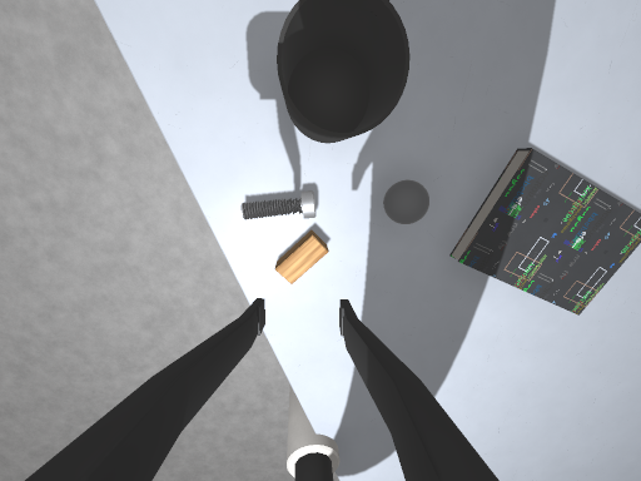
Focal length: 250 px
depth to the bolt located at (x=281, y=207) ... 281 millimeters
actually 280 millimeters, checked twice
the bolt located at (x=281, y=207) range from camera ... 280 millimeters
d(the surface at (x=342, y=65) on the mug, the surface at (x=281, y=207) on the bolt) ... 157 millimeters
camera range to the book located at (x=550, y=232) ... 318 millimeters
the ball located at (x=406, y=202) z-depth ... 263 millimeters
